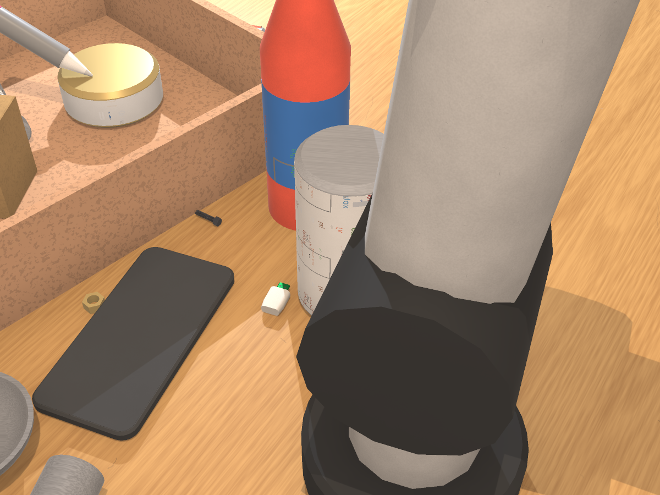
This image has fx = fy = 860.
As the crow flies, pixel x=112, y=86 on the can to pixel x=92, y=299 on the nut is 20.9 cm.
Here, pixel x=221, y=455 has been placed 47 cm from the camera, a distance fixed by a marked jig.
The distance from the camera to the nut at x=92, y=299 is 54.8 cm.
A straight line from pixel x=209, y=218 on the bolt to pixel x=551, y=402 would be 26.2 cm long.
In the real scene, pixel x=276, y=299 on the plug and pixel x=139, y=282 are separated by 9 cm, point to point.
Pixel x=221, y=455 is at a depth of 47 cm.
